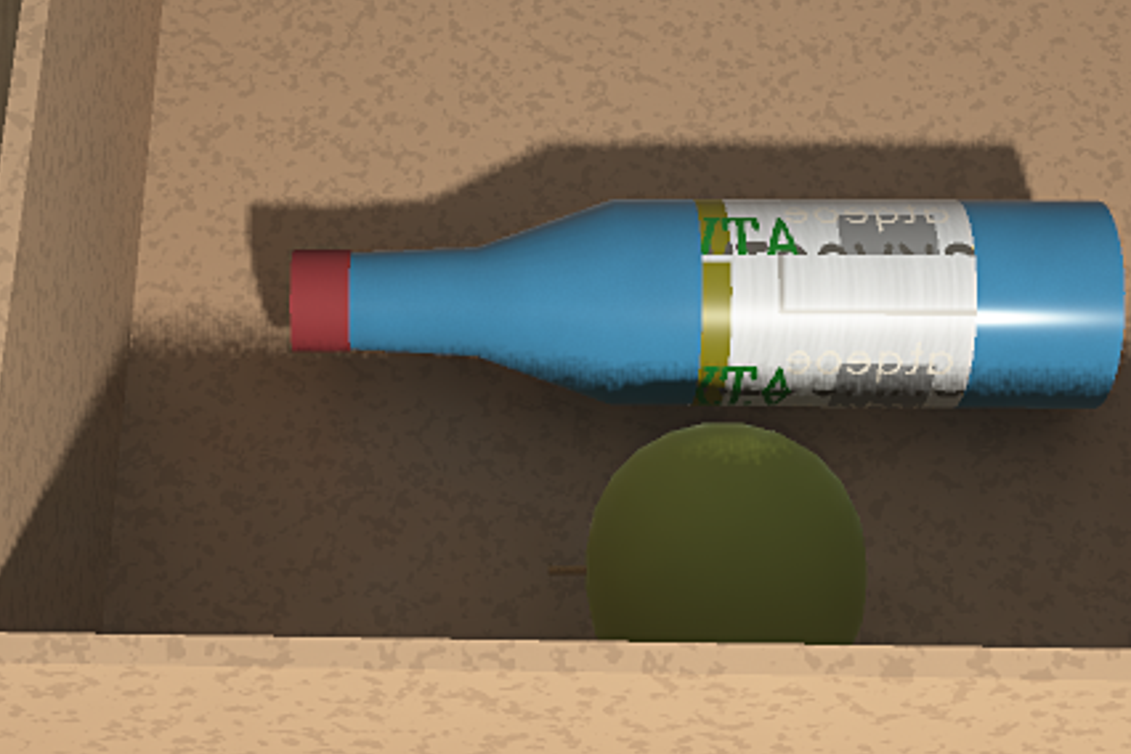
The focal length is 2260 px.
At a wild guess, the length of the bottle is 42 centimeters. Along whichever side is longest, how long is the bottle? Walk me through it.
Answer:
Depth ≈ 63.7 cm
Edges: (290, 303), (1124, 303)
Size in the image = 1124 - 290 = 834 px
Real size = depth · size in the image / focal length = 63.7 · 834 / 2260 = 23.5 cm
